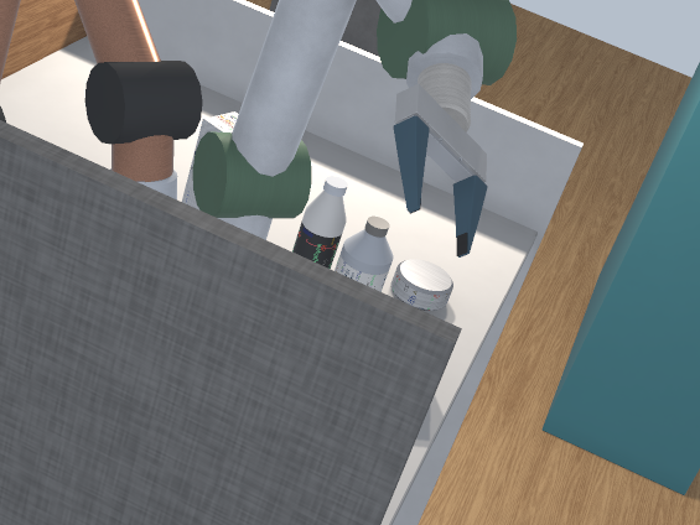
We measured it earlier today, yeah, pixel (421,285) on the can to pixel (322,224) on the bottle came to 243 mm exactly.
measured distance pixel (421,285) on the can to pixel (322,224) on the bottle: 243 mm.
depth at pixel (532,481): 3674 mm.
